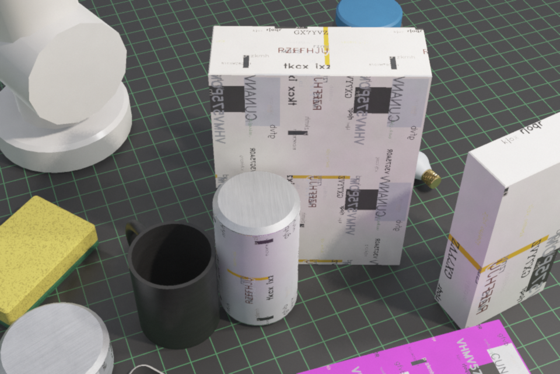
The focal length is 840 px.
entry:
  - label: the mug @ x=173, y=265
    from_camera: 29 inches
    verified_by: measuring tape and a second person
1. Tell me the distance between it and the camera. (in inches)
29 inches
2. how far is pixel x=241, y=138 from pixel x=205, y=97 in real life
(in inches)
11.4 inches
